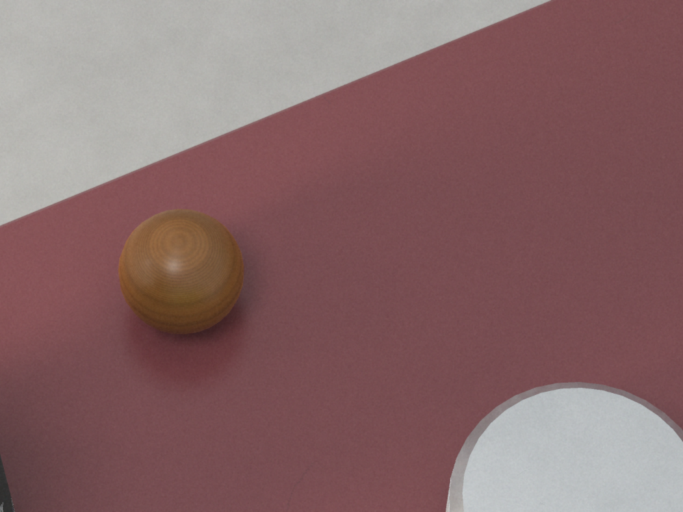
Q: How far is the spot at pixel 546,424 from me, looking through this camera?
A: roughly 78.6 cm
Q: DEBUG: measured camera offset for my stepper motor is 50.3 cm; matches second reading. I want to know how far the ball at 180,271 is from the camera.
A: roughly 80.4 cm
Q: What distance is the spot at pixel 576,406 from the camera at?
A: roughly 78.9 cm
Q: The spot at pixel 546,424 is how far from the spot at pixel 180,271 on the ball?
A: roughly 13 cm
